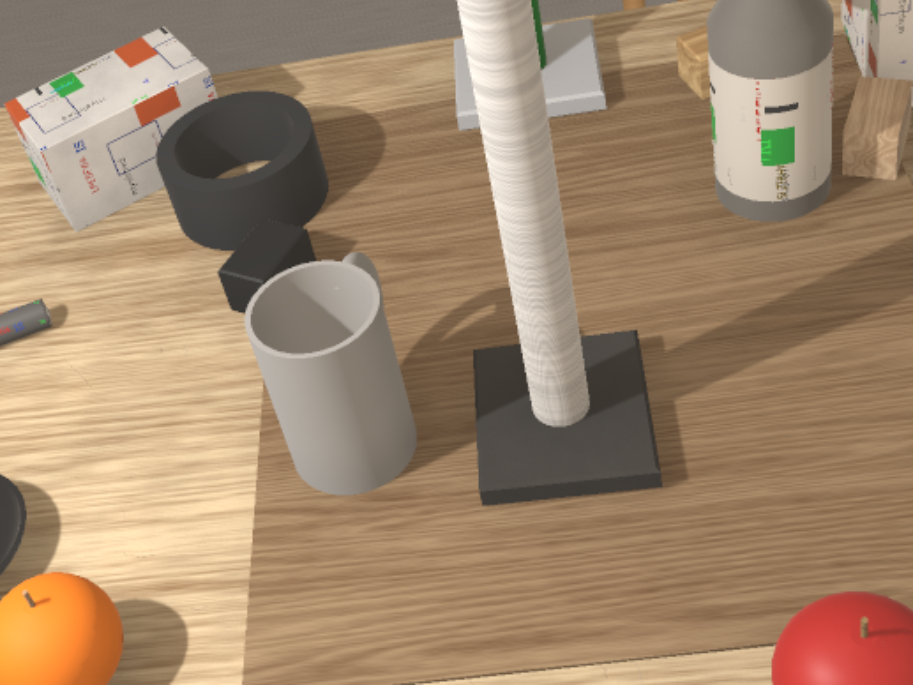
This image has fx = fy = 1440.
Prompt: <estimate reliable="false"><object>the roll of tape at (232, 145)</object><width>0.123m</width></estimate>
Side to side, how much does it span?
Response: 0.095m

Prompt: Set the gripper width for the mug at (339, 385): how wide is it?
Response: 0.064m

